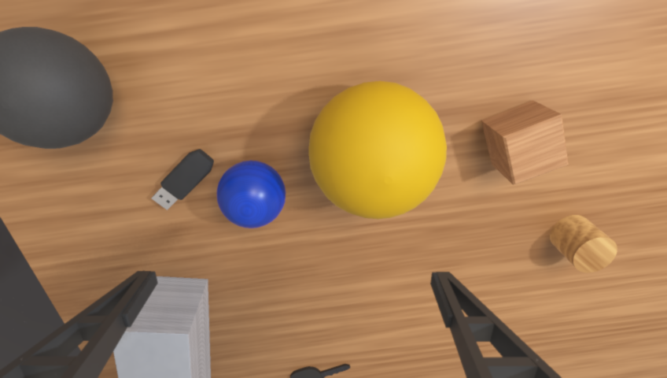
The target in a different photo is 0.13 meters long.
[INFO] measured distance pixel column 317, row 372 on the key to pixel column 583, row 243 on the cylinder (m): 0.22
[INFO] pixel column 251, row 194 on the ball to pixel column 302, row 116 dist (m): 0.06
